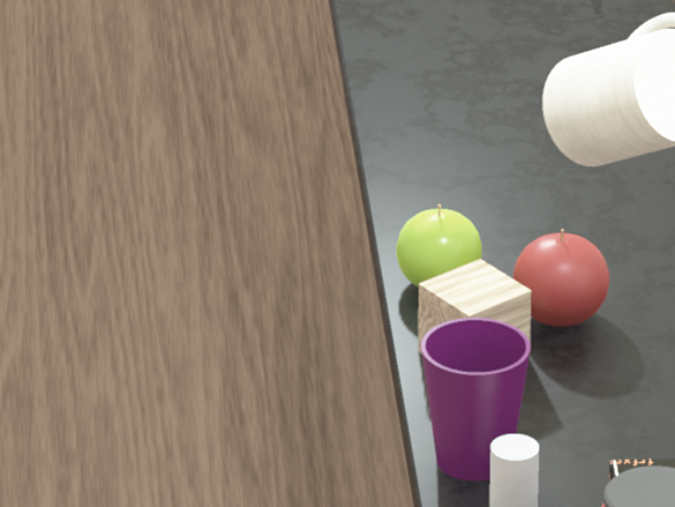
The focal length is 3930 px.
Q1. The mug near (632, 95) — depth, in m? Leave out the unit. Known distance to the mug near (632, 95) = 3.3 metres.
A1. 3.3

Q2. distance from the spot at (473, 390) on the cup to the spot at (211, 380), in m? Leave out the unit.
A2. 1.8

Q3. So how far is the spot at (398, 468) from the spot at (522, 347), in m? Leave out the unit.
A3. 1.55

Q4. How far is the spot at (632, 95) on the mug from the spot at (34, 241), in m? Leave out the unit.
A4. 2.46

